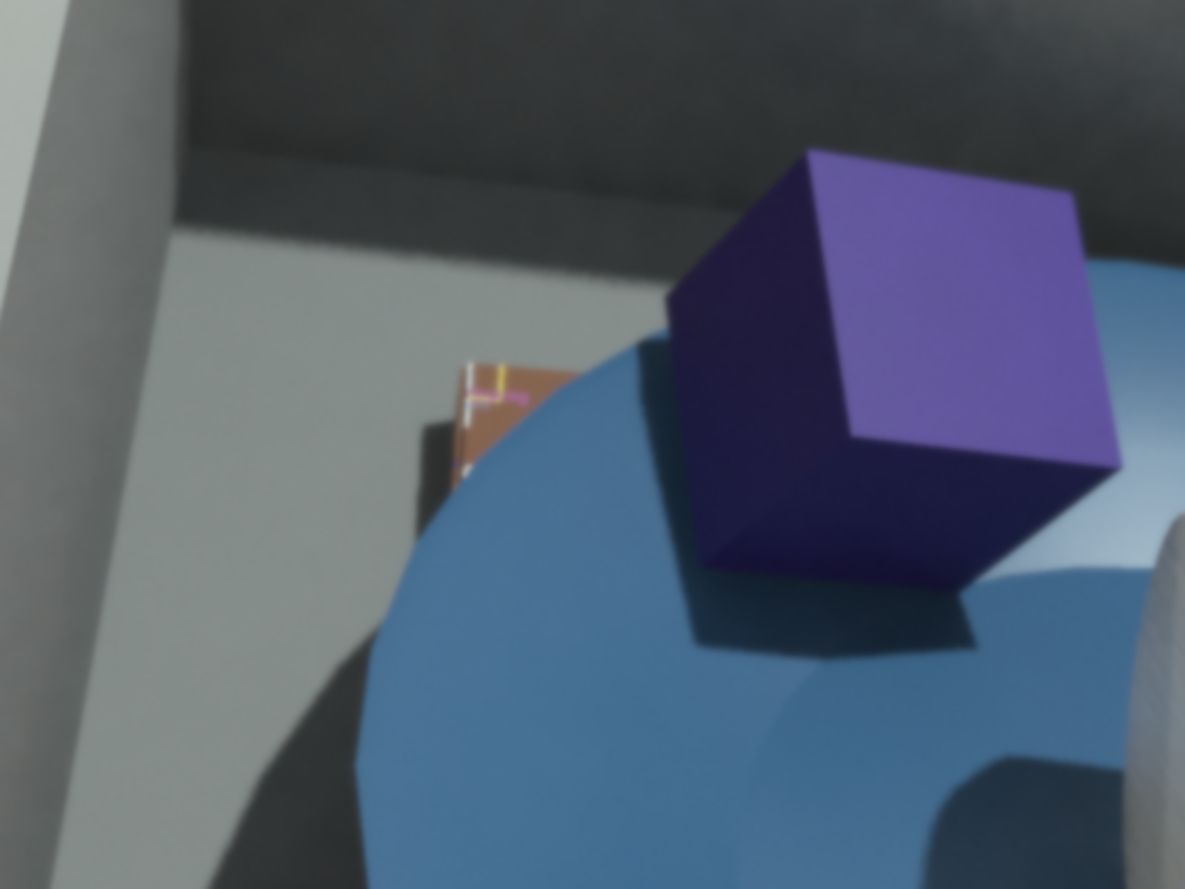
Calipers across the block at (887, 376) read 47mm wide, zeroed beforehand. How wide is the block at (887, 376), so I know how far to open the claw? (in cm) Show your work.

True size = 4.7 cm, as given
No estimate is needed, so the answer is 4.7 cm.
